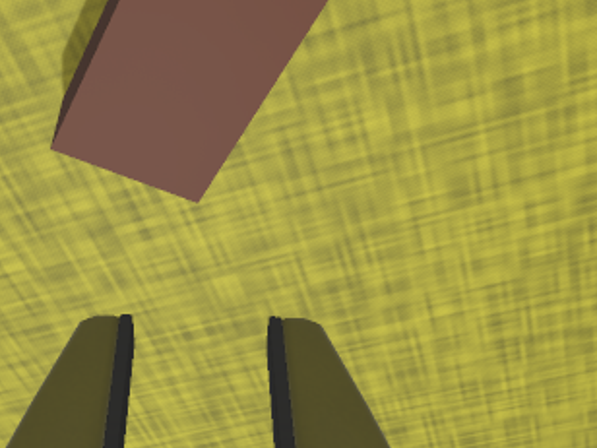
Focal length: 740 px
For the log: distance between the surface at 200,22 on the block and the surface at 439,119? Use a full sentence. The direct distance between the surface at 200,22 on the block and the surface at 439,119 works out to 10.6 cm.
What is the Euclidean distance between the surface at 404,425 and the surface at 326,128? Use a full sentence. Between the surface at 404,425 and the surface at 326,128, the distance is 19.2 cm.
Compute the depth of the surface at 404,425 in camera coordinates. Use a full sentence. The distance from the camera to the surface at 404,425 is 39.9 cm.
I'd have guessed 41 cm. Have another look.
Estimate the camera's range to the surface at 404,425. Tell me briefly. The surface at 404,425 sits 39.9 cm from the camera.
